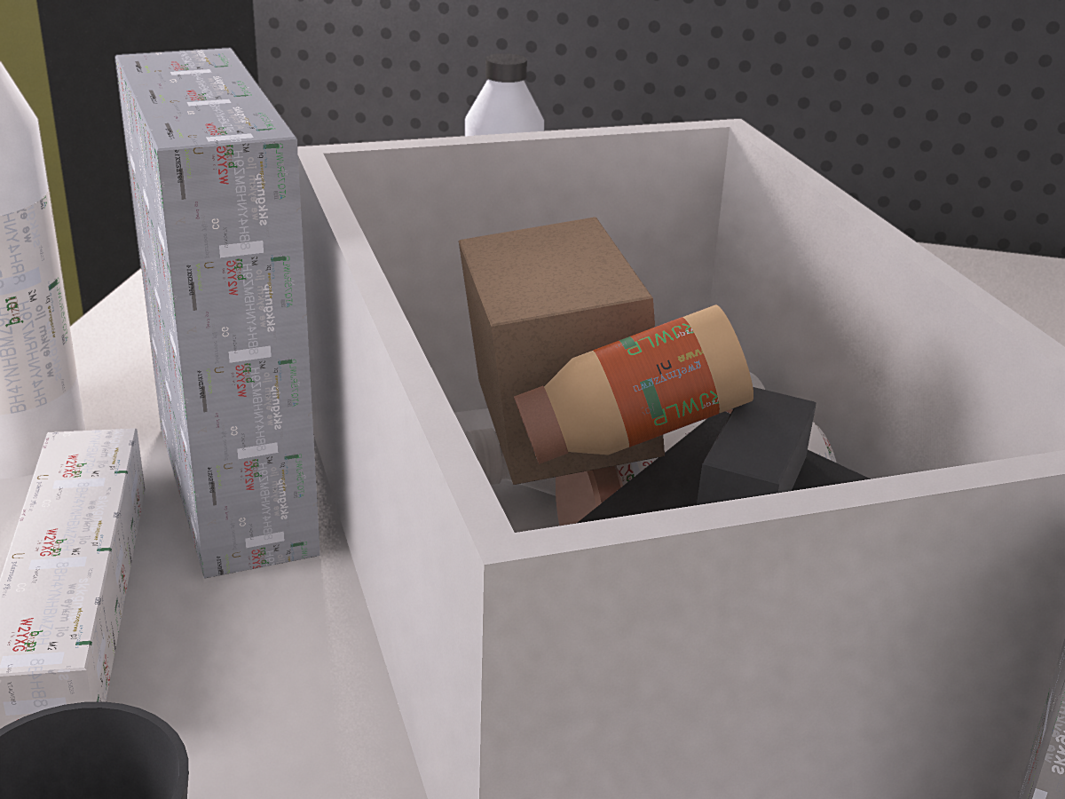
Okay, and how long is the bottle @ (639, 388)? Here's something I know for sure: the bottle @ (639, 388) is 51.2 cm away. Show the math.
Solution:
Distance = 51.2 cm (given)
Edges: (526, 430), (741, 350)
Size in the image = √((741 − 526)² + (430 − 350)²) = 229 px
Focal length ≈ 1310 px
Actual size = distance × size in the image ÷ focal length = 51.2 × 229 ÷ 1310 = 9.0 cm
